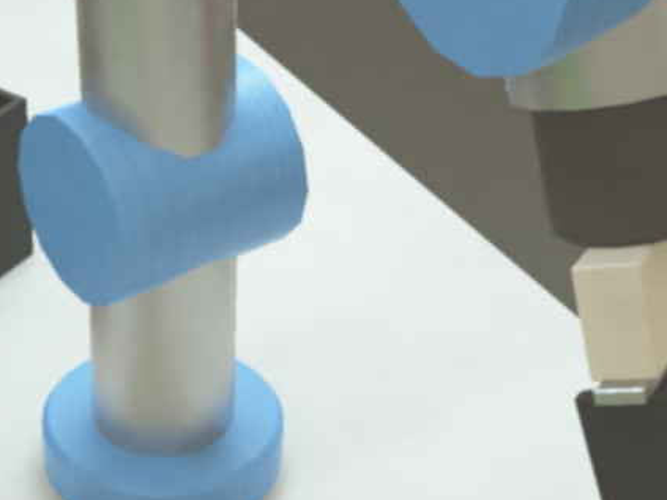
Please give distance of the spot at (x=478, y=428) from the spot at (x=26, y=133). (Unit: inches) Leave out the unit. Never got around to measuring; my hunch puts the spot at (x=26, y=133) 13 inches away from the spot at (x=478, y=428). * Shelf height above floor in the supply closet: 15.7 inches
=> 13.4
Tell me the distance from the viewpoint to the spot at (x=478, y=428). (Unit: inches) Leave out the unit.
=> 49.1
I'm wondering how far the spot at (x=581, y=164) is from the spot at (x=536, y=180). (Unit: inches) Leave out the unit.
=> 73.6
